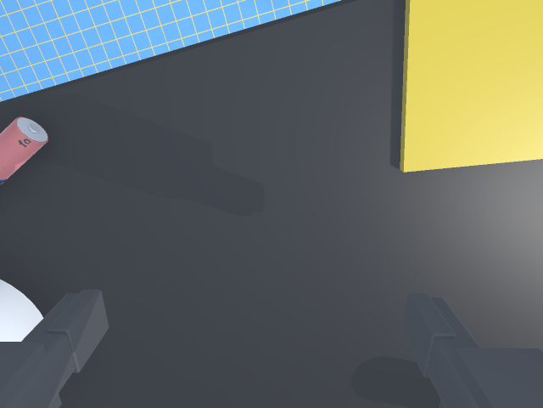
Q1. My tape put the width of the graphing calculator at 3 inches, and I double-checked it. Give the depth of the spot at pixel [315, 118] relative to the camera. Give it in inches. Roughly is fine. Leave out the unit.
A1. 6

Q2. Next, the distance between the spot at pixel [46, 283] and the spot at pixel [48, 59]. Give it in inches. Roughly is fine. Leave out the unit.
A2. 36

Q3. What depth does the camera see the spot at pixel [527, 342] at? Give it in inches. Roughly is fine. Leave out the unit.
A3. 8

